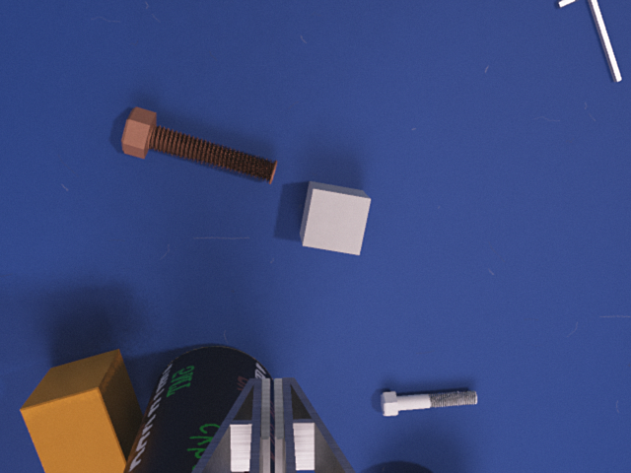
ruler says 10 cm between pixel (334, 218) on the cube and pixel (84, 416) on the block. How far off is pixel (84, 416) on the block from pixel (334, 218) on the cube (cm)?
10 cm.

